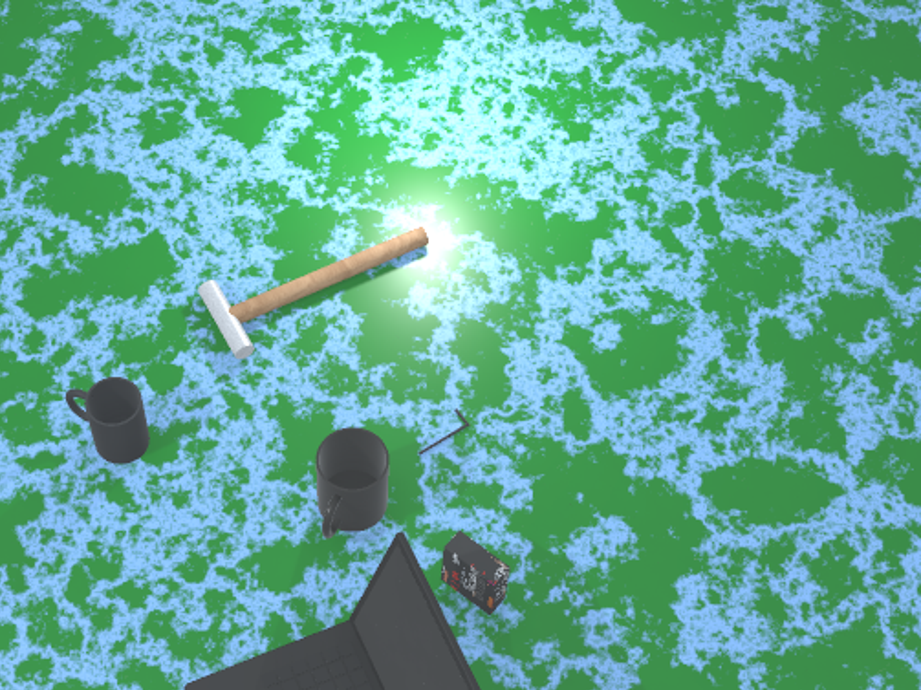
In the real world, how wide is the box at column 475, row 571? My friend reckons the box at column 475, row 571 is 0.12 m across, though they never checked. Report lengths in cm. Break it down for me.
Distance from the camera ≈ 204.2 cm
Edges: (443, 549), (504, 595)
Size in the image = √((504 − 443)² + (595 − 549)²) = 76 px
Focal length ≈ 1800 px
Real size = distance from the camera × size in the image ÷ focal length = 204.2 × 76 ÷ 1800 = 8.6 cm
